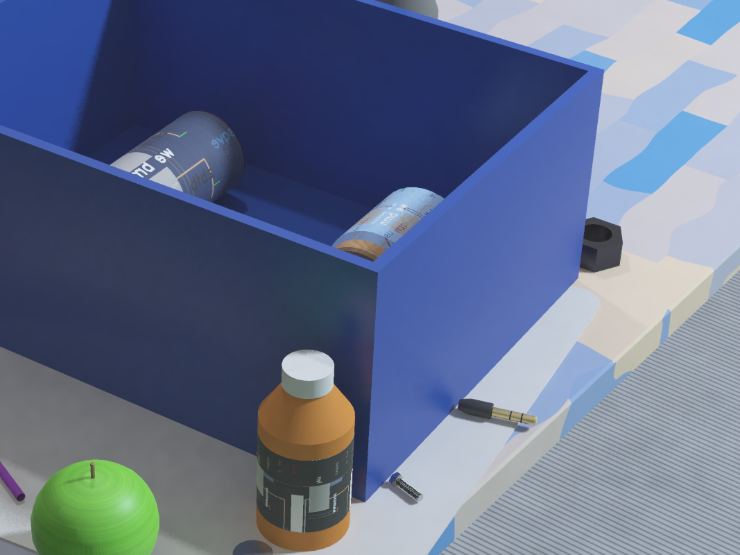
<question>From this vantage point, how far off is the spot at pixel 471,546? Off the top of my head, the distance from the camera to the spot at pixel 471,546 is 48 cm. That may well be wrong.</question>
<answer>249 cm</answer>
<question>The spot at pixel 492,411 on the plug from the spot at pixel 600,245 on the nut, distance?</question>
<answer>20.5 cm</answer>
